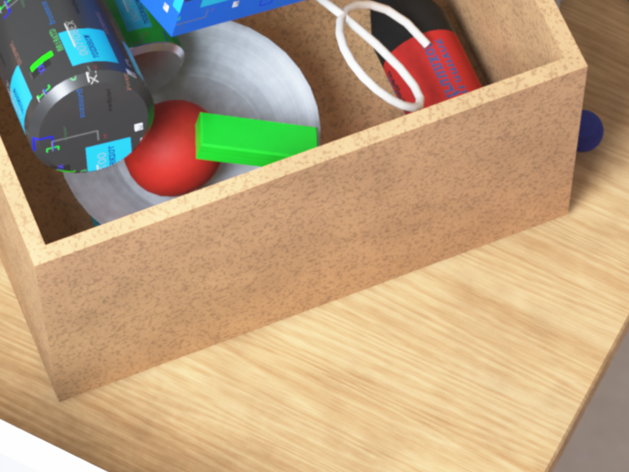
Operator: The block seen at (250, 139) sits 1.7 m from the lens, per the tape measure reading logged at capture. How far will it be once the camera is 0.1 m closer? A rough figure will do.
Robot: 1.6 m
